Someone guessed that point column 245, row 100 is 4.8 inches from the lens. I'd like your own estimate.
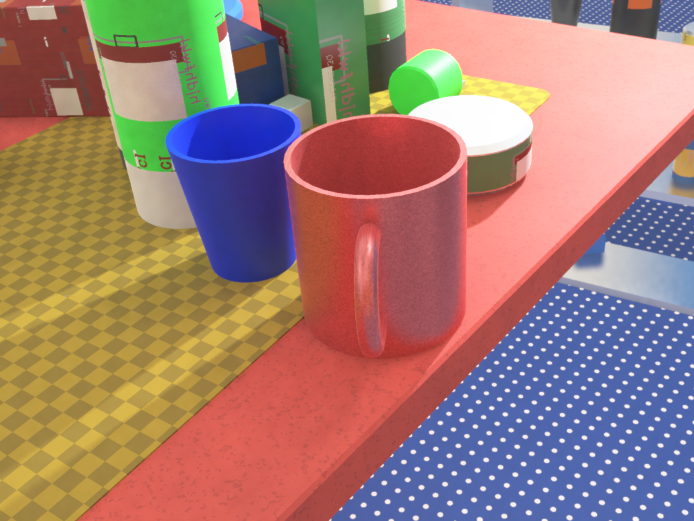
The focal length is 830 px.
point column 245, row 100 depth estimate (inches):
24.3
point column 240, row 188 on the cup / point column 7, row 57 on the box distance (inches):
13.3
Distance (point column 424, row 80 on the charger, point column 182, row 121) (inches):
8.2
